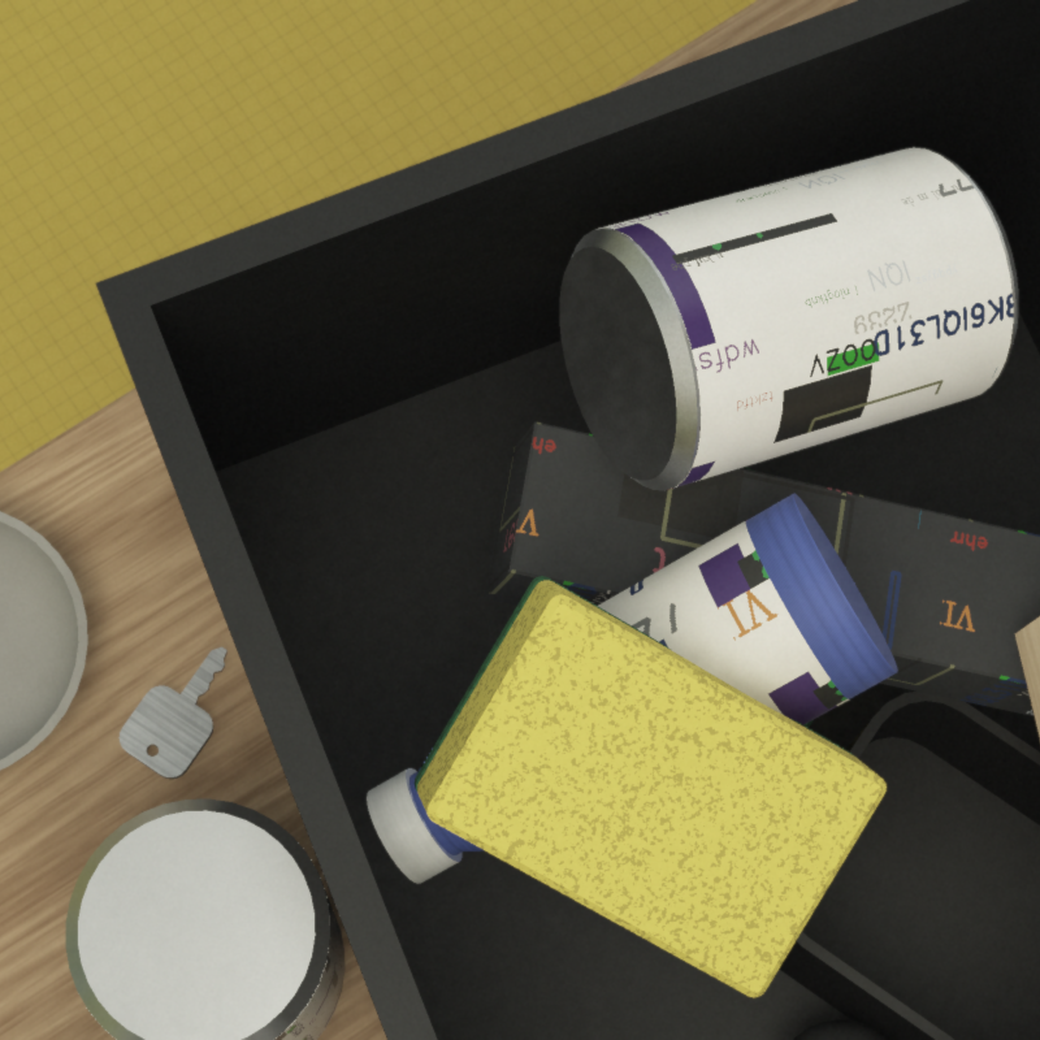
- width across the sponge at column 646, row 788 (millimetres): 68
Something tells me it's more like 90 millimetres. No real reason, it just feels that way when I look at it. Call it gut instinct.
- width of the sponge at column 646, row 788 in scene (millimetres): 68
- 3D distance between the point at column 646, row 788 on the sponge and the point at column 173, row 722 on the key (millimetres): 226
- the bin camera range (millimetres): 822
